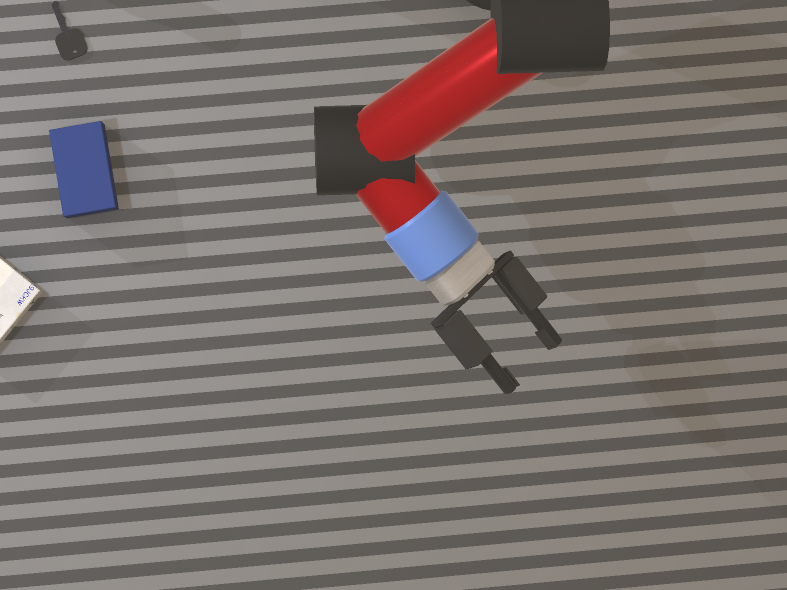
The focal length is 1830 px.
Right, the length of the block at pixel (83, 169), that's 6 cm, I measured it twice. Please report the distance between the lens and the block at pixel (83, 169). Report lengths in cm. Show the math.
Physical size = 6.0 cm (given)
Opposite edges: (76, 125), (91, 213)
Size in the image = √((91 - 76)² + (213 - 125)²) = 89 px
Distance = focal length · physical size / size in the image = 1830 · 6.0 / 89 = 123.4 cm
